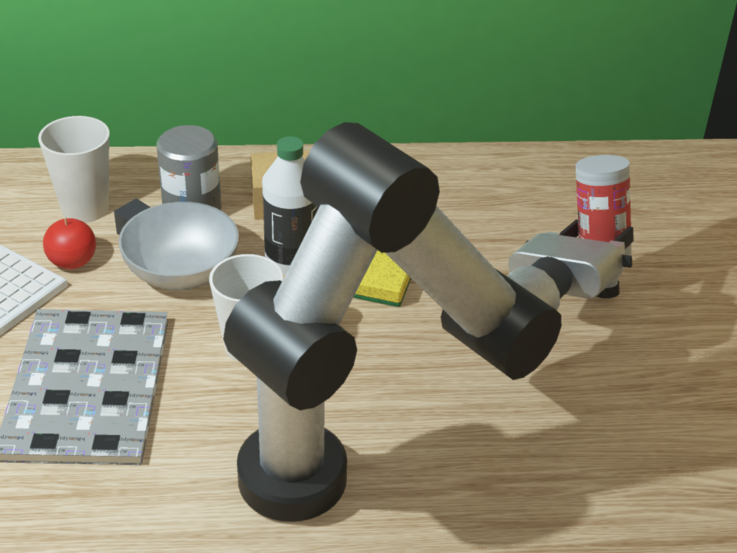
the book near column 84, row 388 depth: 130 centimeters
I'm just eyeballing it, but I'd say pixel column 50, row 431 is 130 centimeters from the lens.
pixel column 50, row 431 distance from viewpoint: 126 centimeters
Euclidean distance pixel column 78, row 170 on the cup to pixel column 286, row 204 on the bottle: 27 centimeters
